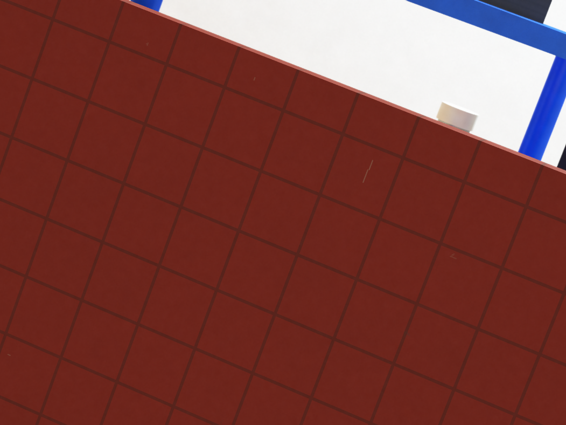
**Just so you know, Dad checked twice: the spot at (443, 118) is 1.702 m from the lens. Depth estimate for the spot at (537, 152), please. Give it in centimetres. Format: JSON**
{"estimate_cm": 143.4}

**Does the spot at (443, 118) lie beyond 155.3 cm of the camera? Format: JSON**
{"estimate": true}

